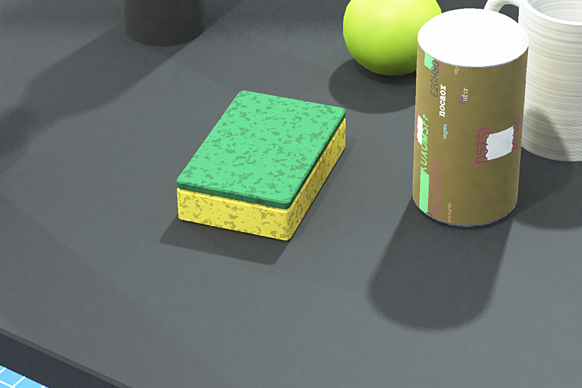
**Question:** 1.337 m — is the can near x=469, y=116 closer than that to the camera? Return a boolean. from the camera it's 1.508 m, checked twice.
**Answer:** false

